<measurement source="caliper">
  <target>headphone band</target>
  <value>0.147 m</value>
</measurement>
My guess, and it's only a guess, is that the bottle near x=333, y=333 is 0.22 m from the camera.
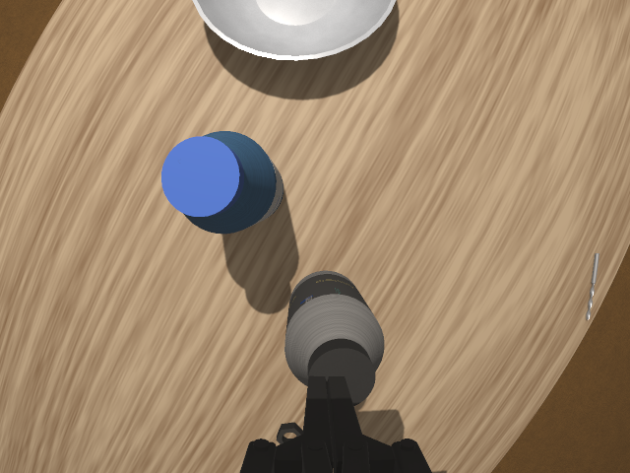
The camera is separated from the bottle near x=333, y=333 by 0.195 m.
